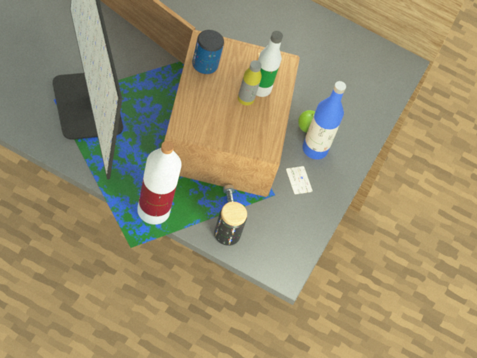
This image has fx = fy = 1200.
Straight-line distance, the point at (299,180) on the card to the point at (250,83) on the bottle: 34 centimeters.
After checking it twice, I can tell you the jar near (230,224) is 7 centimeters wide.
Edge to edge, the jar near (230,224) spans 7 centimeters.
